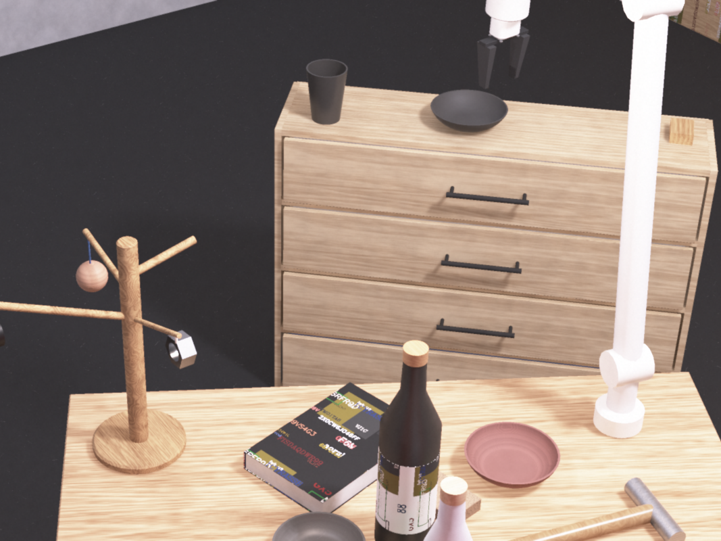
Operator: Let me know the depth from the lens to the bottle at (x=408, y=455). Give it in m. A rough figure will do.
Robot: 1.8 meters
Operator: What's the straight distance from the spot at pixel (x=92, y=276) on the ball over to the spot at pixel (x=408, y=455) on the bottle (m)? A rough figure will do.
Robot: 0.5 meters
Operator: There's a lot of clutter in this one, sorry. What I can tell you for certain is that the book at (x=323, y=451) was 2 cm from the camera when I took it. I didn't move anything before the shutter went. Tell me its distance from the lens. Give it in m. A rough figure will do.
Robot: That 2 cm doesn't fit this picture. I'd estimate 2 meters.
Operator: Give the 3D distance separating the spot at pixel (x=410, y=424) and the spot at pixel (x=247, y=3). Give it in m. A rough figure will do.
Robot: 3.7 meters
